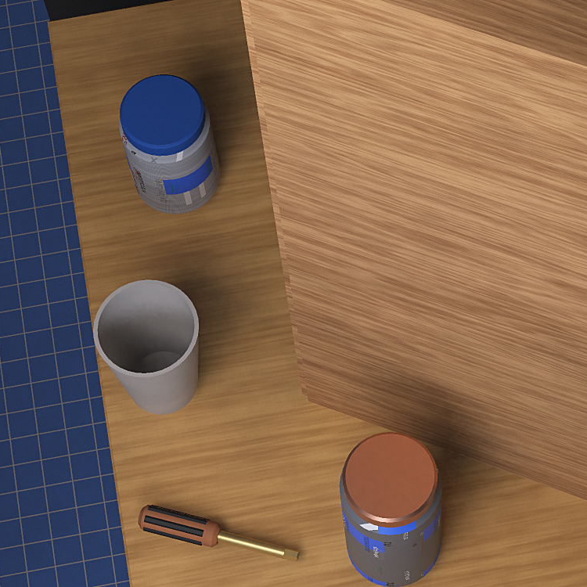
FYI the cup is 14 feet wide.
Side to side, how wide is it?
It looks closer to 0.2 feet, so I'd double-check that 14 feet.
